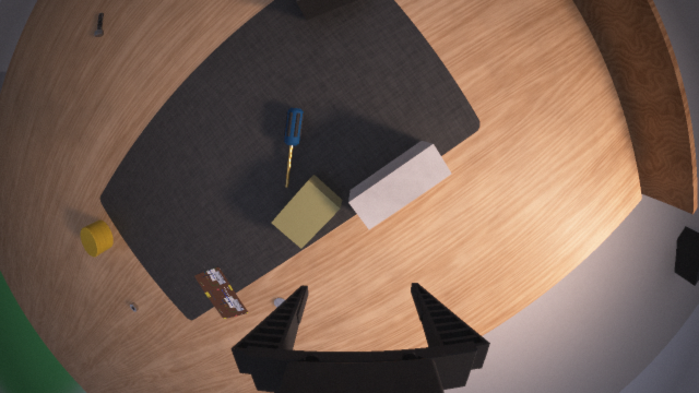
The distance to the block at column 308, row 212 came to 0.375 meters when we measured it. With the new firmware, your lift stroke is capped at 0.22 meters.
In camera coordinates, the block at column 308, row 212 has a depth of 0.375 meters.
